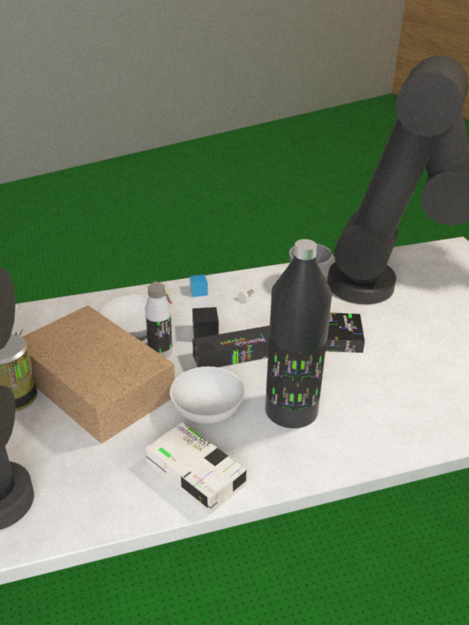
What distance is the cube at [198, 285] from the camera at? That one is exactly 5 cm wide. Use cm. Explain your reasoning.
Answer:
True size = 5.0 cm (your figure)
Edges: (189, 286), (207, 284)
Apparent size = sqrt((207 - 189)^2 + (286 - 284)^2) = 18 px
Focal length: about 660 px
Depth = focal length * true size / apparent size = 660 * 5.0 / 18 = 183.3 cm
